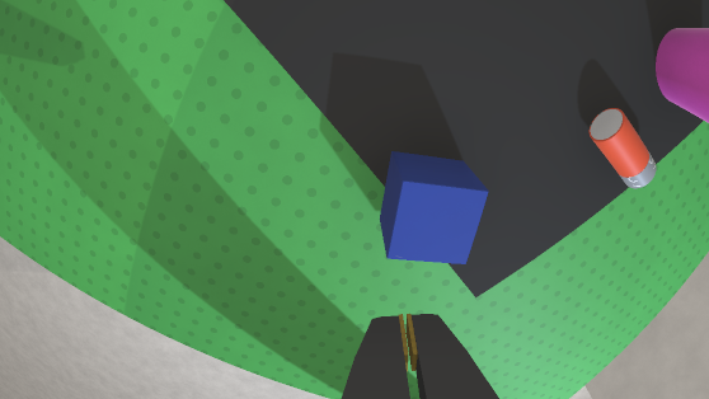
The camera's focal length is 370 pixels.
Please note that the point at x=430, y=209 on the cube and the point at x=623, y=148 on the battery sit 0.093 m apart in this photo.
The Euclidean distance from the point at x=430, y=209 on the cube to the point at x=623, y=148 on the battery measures 0.093 m.
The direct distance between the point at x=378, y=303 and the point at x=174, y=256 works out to 0.107 m.
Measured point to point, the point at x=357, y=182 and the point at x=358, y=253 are 0.036 m apart.
